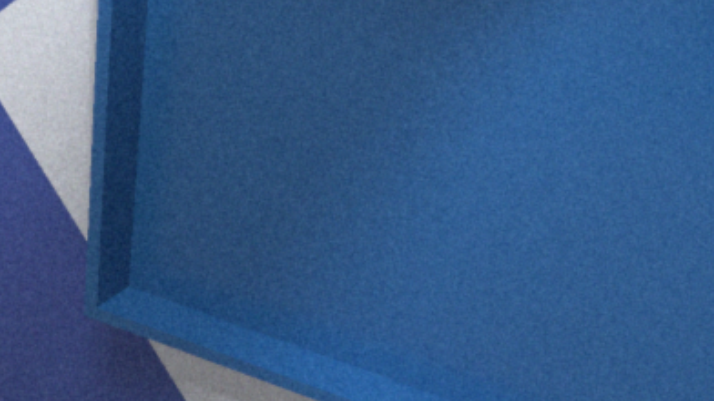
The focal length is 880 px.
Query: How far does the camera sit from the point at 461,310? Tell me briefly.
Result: 32.4 centimeters, roughly.
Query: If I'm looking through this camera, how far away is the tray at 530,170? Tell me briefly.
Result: Maybe 29.8 centimeters.
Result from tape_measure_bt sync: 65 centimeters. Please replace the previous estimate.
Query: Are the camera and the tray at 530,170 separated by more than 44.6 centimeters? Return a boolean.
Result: true
